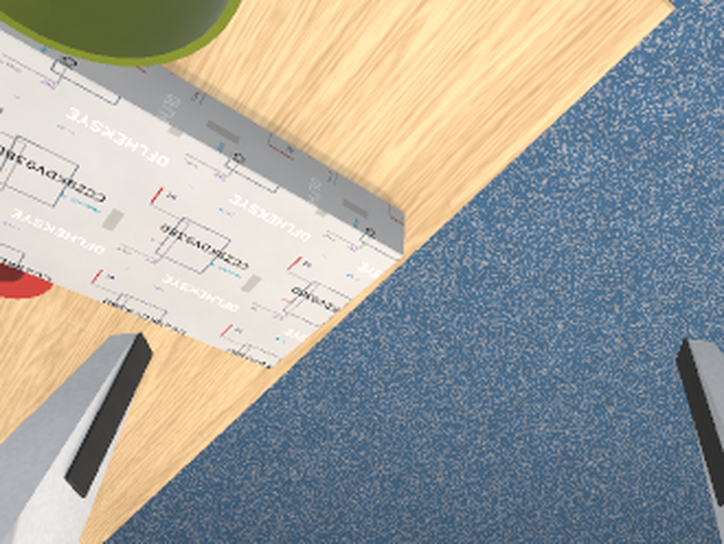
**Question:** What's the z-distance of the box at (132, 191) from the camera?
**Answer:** 13.9 inches

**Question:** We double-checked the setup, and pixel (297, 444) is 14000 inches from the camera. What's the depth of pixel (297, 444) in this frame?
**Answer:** It looks closer to 90.4 inches, so I'd double-check that 14000 inches.

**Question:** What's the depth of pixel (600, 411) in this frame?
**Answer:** 80.3 inches

